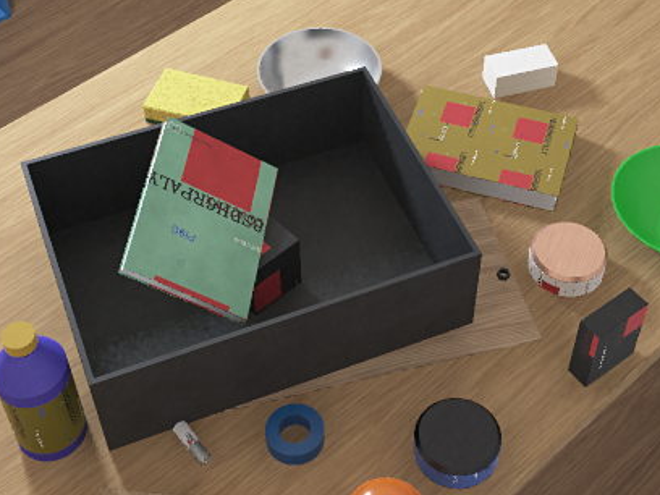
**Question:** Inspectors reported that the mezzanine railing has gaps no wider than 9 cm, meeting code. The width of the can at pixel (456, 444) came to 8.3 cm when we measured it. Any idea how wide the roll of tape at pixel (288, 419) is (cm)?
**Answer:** About 5.7 cm.

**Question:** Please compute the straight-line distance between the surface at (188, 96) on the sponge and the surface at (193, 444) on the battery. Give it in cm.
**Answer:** About 48 cm.

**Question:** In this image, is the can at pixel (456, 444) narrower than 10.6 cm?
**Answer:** Yep.

